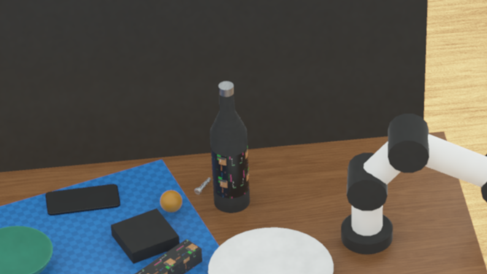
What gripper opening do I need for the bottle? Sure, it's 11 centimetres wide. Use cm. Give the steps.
Physical size = 11.0 cm (from the question)
There's nothing to calculate: the width is 11.0 cm.
